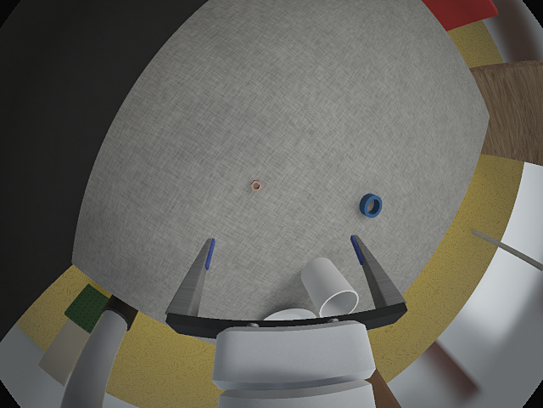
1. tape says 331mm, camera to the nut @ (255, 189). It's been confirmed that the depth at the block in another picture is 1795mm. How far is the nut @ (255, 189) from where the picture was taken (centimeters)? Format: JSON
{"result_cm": 33.1}
